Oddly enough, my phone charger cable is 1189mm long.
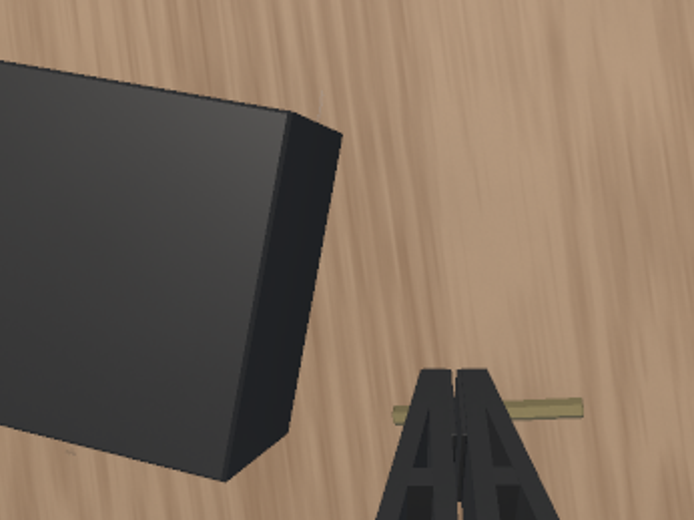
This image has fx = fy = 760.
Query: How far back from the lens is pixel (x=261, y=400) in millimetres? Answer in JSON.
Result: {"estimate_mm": 170}
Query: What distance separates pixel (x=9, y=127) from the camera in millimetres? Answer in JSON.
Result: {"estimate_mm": 167}
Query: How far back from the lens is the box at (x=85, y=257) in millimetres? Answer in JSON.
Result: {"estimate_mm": 164}
